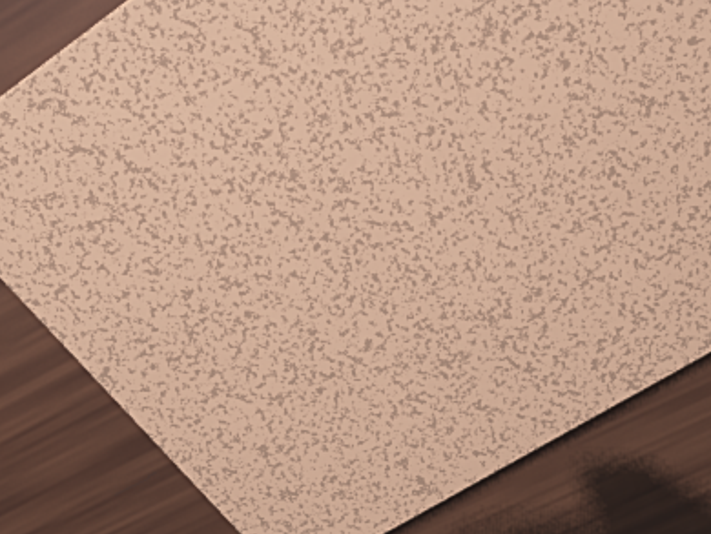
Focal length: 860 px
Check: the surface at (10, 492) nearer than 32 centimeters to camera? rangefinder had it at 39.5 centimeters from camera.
Nope
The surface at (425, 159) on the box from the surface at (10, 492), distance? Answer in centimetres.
26 centimeters
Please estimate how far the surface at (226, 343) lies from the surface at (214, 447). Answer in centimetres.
3.9 centimeters
